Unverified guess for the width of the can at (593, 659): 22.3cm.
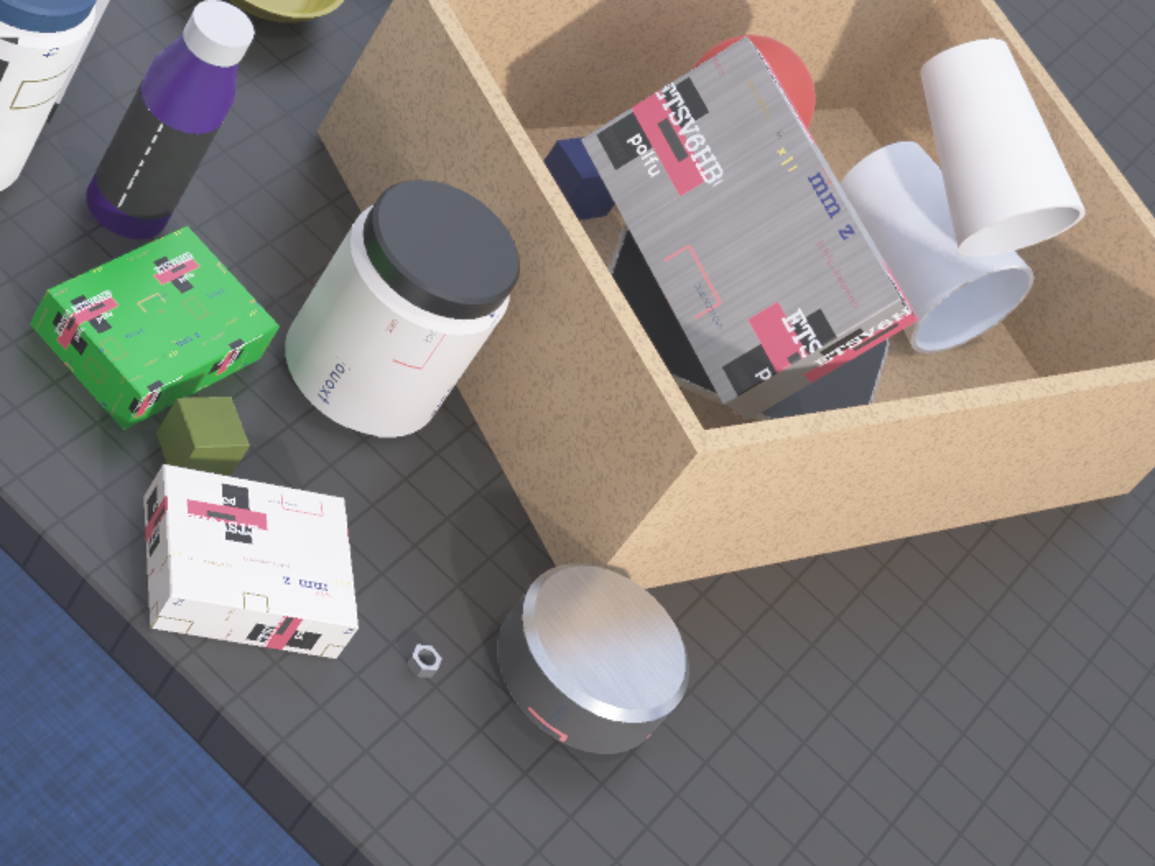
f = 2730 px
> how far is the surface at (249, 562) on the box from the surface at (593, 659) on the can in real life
Around 16.4cm, point to point.
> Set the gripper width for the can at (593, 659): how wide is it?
Probably around 8.3cm.
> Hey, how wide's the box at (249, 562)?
9.3cm or so.
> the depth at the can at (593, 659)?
It's 122.3cm away.
